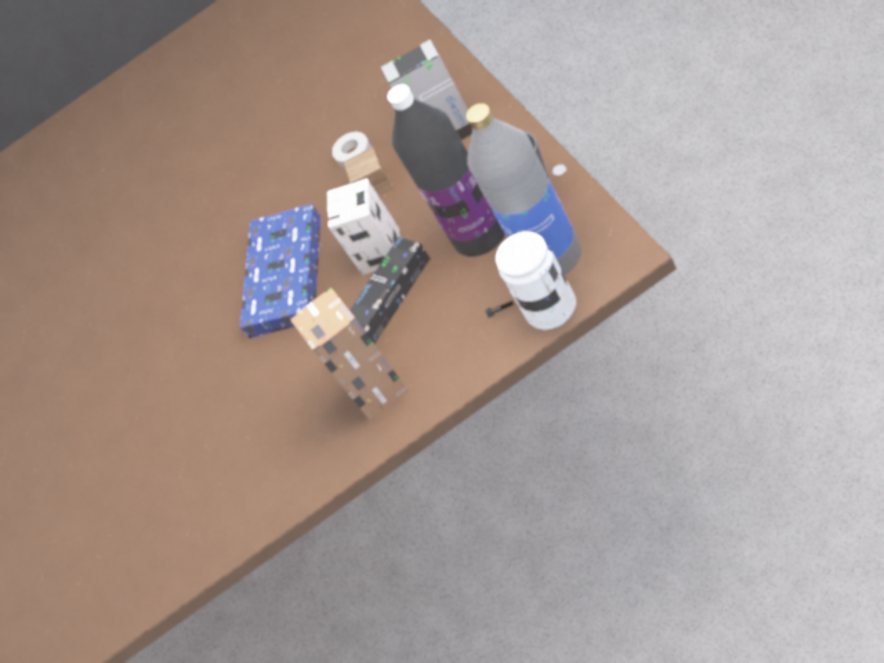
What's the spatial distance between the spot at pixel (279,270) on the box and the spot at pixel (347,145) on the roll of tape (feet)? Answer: 0.9 feet
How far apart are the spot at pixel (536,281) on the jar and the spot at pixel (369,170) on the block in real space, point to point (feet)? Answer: 1.5 feet
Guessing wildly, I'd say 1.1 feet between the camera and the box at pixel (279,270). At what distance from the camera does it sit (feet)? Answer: 7.1 feet
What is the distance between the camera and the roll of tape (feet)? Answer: 7.6 feet
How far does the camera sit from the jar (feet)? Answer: 6.1 feet
